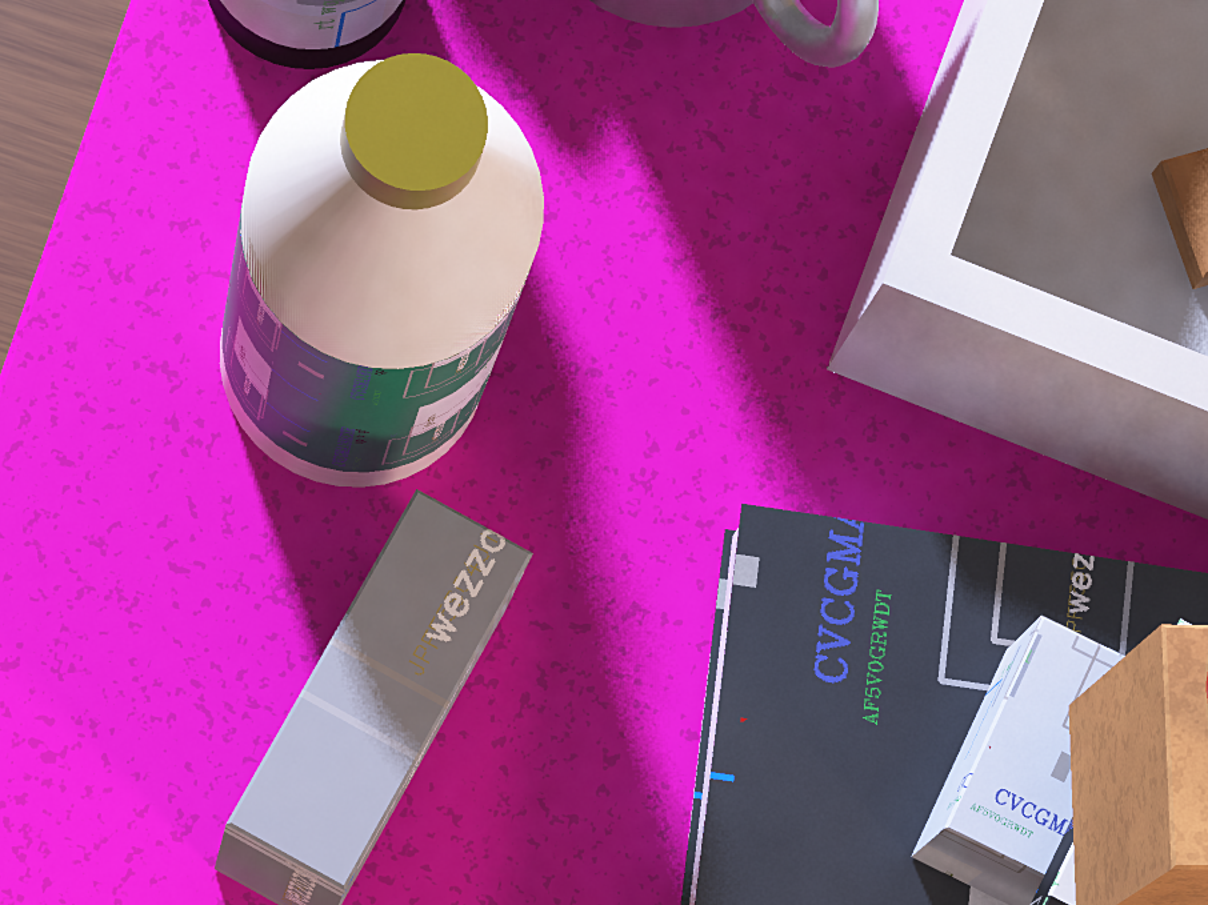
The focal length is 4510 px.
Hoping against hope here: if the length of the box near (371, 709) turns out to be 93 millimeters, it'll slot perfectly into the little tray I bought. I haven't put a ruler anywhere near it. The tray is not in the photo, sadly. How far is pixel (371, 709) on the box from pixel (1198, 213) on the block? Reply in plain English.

Close to 257 millimeters.

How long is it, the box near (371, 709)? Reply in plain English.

Roughly 103 millimeters.

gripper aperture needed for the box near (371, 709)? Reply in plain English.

That'd be about 31 millimeters.

